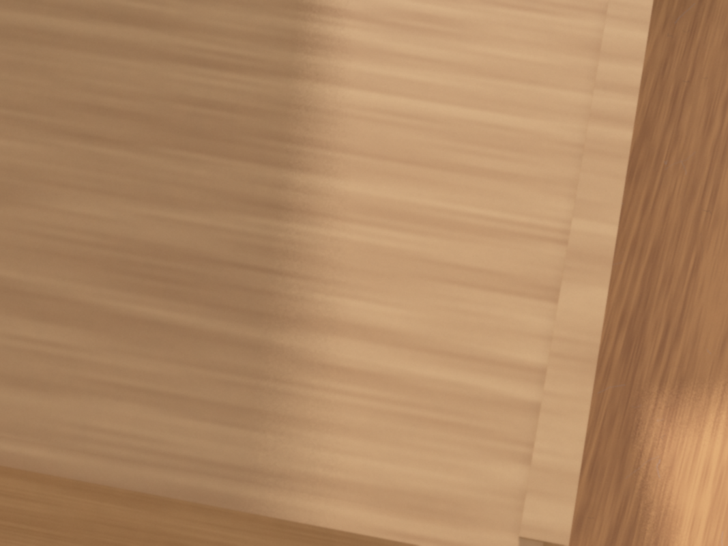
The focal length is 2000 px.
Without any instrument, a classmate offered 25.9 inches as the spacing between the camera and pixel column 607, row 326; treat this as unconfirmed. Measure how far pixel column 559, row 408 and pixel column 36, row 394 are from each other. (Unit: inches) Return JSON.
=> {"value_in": 2.7}
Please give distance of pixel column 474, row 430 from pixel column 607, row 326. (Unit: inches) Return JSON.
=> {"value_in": 12.8}
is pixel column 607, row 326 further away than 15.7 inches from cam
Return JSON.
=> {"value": true}
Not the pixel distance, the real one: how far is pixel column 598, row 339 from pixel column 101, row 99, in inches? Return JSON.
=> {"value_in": 3.1}
